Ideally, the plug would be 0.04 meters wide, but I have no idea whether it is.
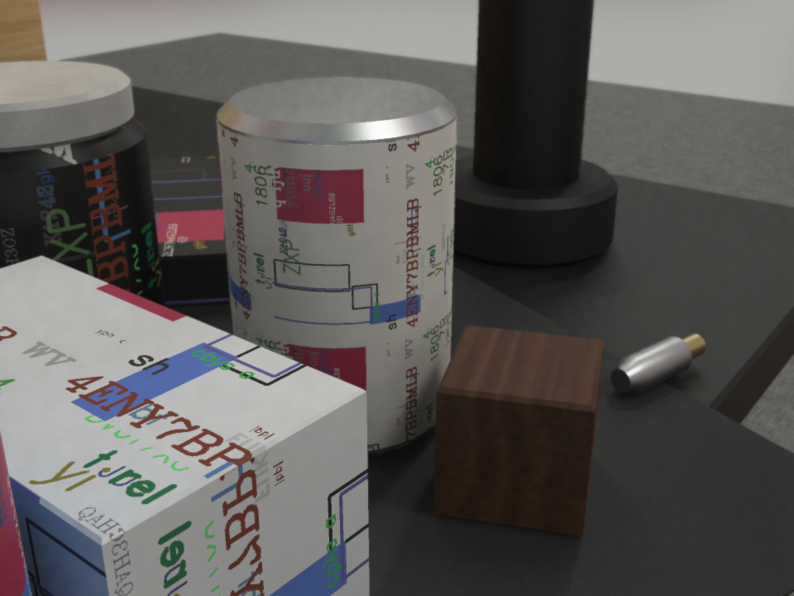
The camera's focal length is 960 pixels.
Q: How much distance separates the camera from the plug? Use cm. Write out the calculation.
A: Actual size ≈ 1.3 cm
Edges: (650, 346), (666, 379)
Size in the image = √((666 - 650)² + (379 - 346)²) = 37 px
Distance from the camera = focal length × actual size / size in the image = 960 × 1.3 / 37 = 33.7 cm
